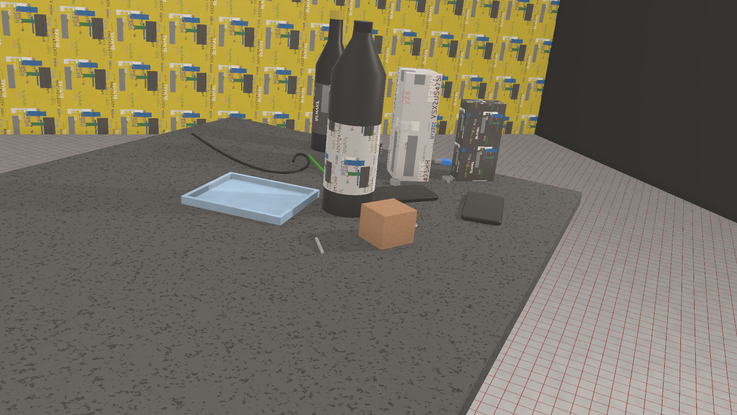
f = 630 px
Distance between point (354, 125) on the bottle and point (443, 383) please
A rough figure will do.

About 48 cm.

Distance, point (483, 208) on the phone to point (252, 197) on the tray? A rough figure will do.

About 41 cm.

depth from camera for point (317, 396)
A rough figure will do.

About 61 cm.

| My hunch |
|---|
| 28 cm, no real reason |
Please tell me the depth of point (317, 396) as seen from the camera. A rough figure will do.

About 61 cm.

